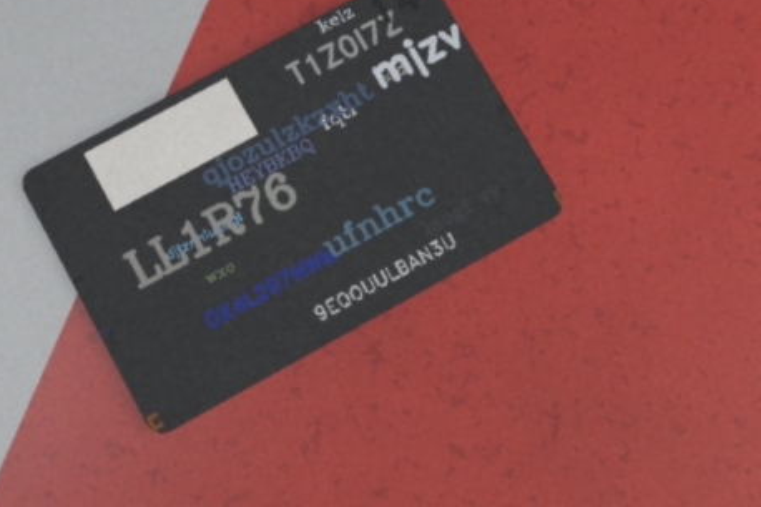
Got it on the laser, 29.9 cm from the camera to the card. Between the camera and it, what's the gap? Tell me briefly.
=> From what you told me, 29.9 cm.
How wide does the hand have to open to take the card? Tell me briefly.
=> 5.4 cm wide.
